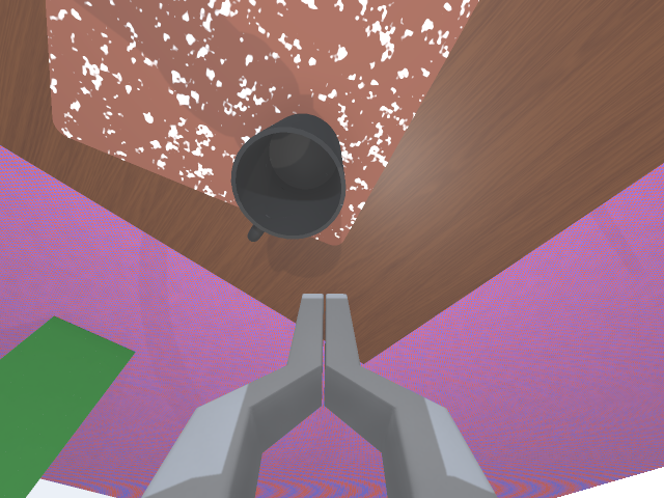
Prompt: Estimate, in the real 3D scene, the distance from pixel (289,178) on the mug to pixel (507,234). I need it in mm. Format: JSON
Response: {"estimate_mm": 269}

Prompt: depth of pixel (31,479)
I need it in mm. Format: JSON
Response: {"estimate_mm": 1150}

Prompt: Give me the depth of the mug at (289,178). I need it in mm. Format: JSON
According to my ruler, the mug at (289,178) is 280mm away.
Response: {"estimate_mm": 280}

